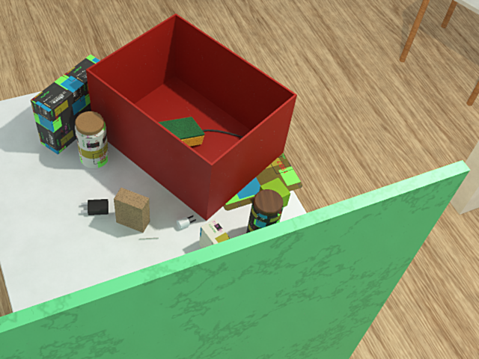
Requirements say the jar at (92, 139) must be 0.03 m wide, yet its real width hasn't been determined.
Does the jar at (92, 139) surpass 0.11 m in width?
no
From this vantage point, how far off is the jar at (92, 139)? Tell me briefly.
Depth: 1.49 m.
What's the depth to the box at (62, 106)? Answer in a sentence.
I'd estimate 1.51 m.
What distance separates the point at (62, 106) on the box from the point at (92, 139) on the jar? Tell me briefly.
Approximately 0.11 m.
